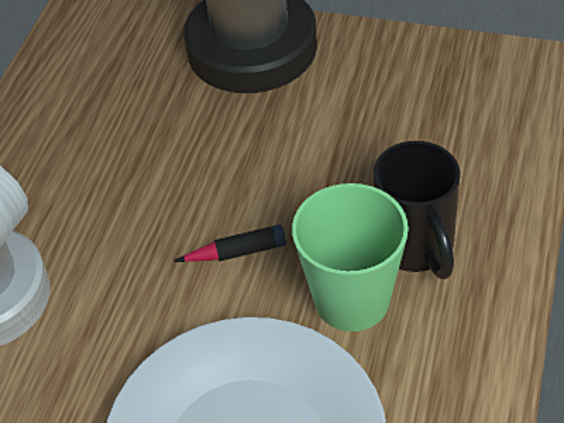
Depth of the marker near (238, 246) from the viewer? 90 cm.
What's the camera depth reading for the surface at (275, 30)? 101.8 cm.
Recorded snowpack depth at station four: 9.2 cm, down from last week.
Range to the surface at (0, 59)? 229.6 cm.
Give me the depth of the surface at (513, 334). 84.8 cm.
